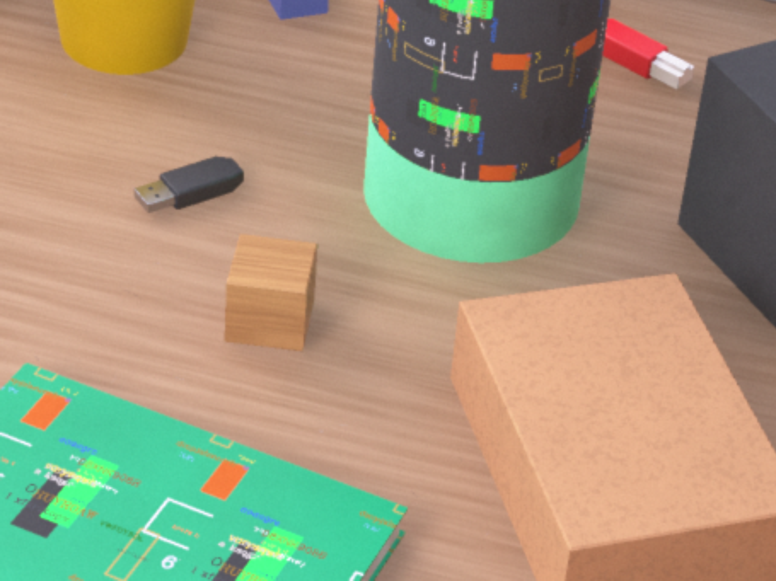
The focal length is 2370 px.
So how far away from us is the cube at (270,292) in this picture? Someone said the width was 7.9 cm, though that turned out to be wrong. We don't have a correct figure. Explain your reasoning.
Real size ≈ 3.1 cm
Opposite edges: (226, 287), (313, 297)
Apparent size = √((313 - 226)² + (297 - 287)²) = 88 px
Depth = focal length · real size / apparent size = 2370 · 3.1 / 88 = 83.5 cm
